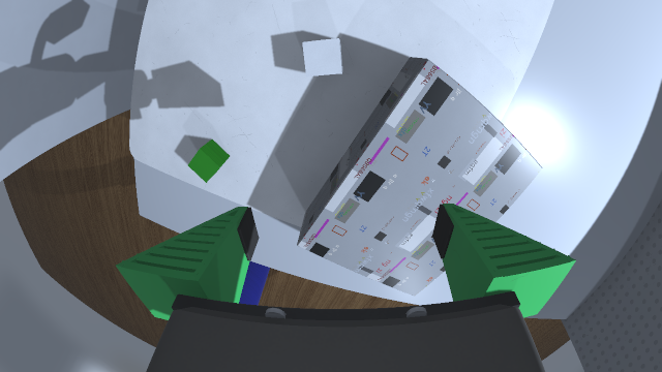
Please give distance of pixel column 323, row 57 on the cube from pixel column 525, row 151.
16.2 centimetres
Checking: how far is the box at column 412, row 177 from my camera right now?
17.3 centimetres
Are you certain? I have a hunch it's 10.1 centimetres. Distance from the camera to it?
17.3 centimetres
